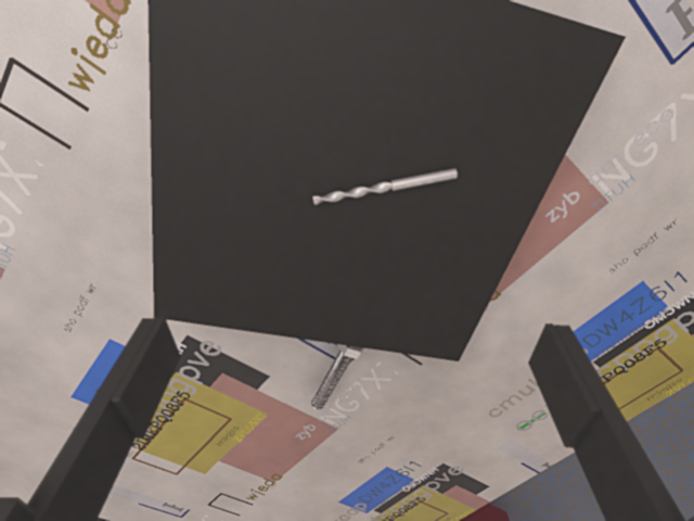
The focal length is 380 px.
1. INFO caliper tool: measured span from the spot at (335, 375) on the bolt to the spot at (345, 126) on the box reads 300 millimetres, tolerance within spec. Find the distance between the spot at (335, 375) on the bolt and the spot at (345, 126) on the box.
300 millimetres
